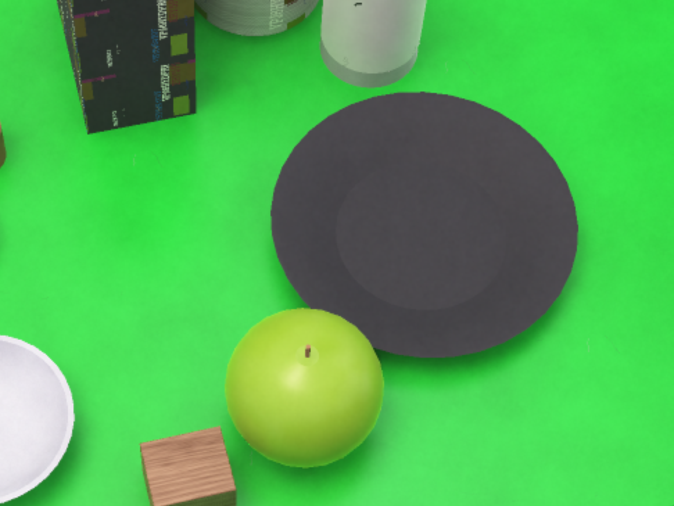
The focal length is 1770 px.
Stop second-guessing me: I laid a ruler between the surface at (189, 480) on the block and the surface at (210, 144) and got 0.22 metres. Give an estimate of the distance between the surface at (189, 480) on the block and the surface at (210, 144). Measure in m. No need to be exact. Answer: 0.22
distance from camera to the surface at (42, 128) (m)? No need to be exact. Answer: 1
